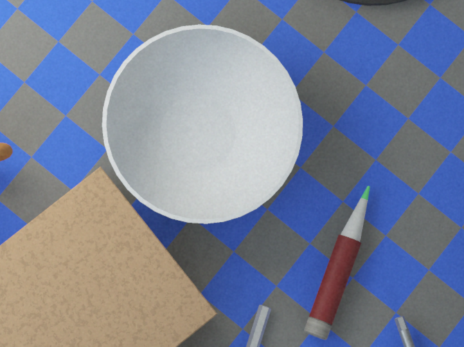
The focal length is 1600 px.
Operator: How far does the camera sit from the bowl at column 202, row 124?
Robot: 49.4 in
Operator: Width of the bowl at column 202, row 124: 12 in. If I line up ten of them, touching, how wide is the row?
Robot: 120 in
